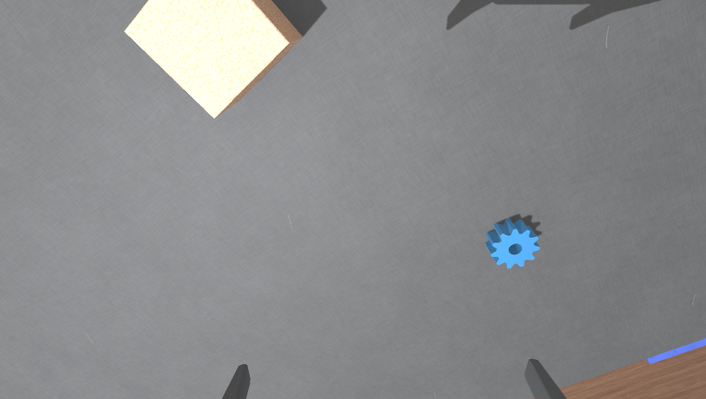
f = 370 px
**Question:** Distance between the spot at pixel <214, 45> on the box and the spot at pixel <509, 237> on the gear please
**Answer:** 31.7 cm

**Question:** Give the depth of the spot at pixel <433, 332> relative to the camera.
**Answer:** 47.1 cm

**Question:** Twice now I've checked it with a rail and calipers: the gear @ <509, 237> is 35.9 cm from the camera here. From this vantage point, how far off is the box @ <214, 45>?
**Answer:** 25.1 cm

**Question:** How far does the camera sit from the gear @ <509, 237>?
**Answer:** 35.9 cm

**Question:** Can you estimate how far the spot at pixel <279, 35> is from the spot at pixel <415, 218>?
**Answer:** 21.2 cm

